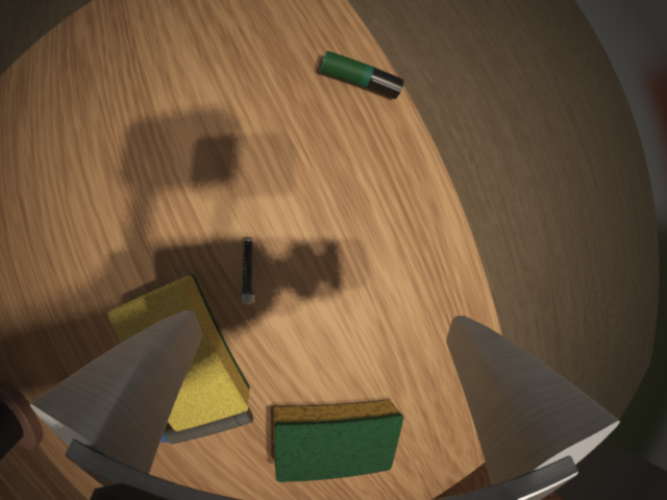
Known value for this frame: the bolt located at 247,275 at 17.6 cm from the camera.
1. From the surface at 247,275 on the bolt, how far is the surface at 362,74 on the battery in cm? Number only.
16.4
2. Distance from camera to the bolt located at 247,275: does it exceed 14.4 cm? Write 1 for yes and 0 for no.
1
